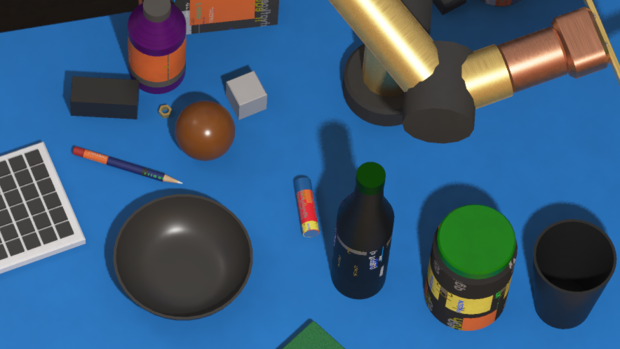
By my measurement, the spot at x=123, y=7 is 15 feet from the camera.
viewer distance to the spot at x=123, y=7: 15 feet
